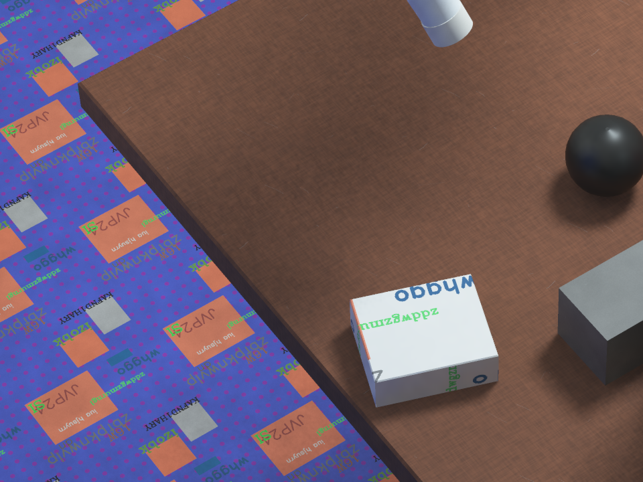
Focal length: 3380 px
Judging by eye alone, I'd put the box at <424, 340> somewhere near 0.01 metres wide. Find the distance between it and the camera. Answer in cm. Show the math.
Physical span ~ 8.9 cm
Edges: (360, 354), (487, 326)
Apparent span = sqrt((487 - 360)**2 + (354 - 326)**2) = 130 px
Depth = focal length * physical span / apparent span = 3380 * 8.9 / 130 = 231.4 cm
